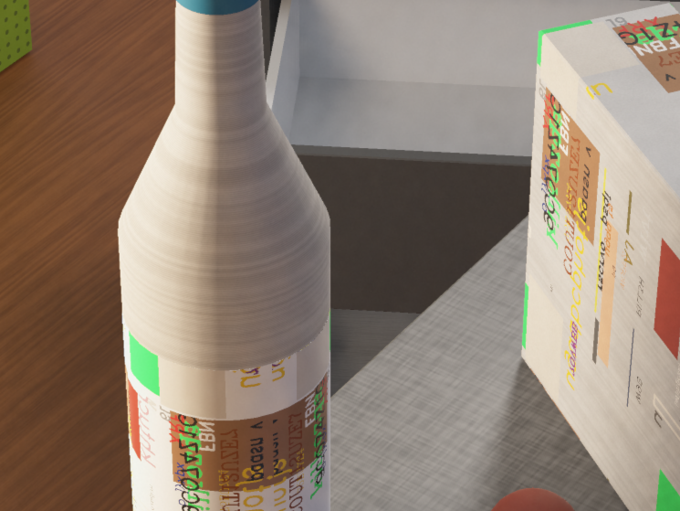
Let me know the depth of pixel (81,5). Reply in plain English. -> Roughly 119.4 inches from the viewpoint.
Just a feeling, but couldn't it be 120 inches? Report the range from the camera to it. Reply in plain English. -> The depth is 119.4 inches.
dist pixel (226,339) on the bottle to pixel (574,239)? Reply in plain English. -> Around 8.5 inches, point to point.
